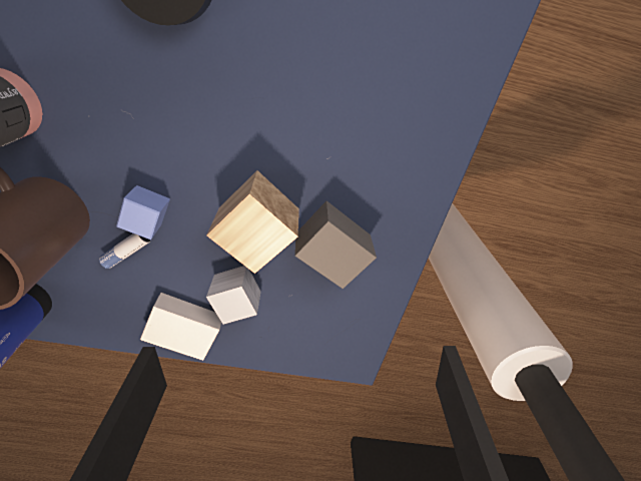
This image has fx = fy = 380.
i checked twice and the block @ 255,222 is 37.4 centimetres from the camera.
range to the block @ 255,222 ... 37.4 centimetres
